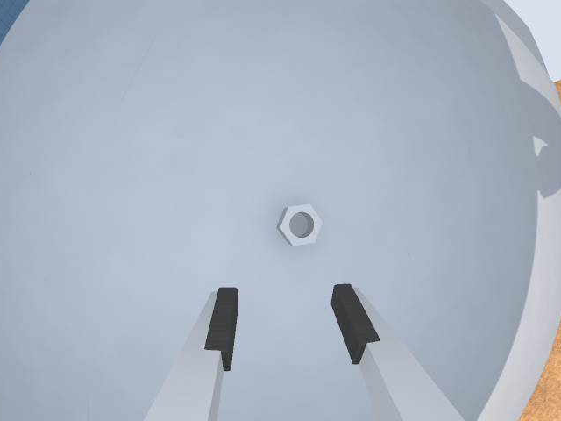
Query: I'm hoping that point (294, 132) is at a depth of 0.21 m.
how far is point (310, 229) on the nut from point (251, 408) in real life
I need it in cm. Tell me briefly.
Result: Looks like 15.7 centimeters.
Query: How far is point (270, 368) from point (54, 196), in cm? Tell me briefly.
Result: Close to 21.9 centimeters.
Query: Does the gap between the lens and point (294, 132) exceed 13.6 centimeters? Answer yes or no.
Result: Yes.
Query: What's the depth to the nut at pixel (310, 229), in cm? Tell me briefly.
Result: It's roughly 17.1 centimeters from the lens.
